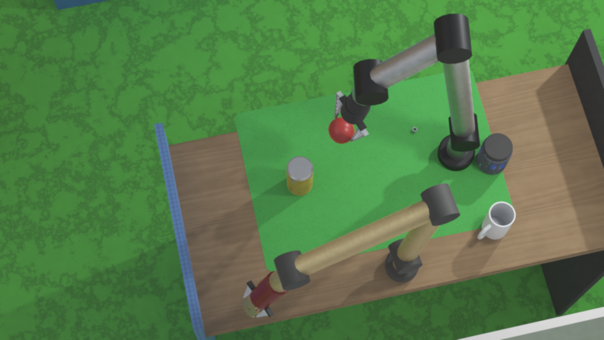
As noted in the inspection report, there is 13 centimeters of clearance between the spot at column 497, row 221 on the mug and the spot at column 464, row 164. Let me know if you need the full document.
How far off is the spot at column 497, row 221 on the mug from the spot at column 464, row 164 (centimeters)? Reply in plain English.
13 centimeters, going by the figure you gave.
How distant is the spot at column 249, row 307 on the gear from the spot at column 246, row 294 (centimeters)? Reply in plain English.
I get 3 centimeters.
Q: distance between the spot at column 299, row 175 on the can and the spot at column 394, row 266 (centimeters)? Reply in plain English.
I get 25 centimeters.
